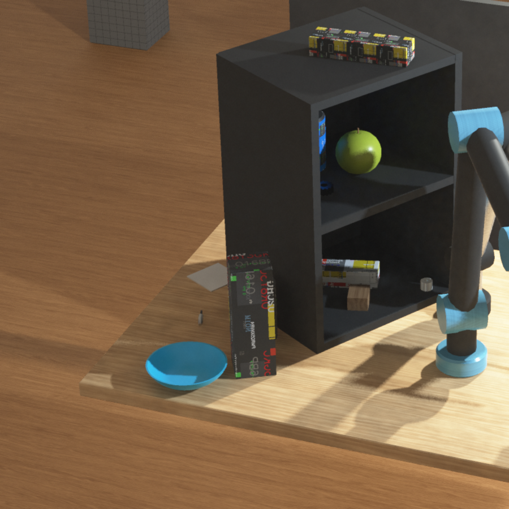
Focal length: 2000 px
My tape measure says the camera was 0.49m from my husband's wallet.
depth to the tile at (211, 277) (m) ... 3.85
